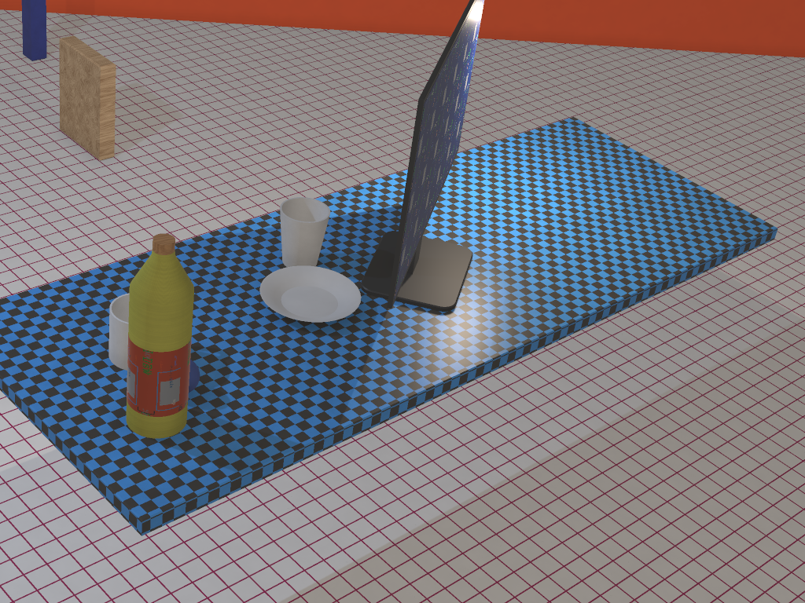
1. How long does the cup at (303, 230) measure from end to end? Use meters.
Around 0.12 metres
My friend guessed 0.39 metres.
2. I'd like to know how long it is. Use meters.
Around 0.12 metres
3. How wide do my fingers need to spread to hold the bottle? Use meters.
Around 0.09 metres
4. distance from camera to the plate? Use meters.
Around 2.32 metres
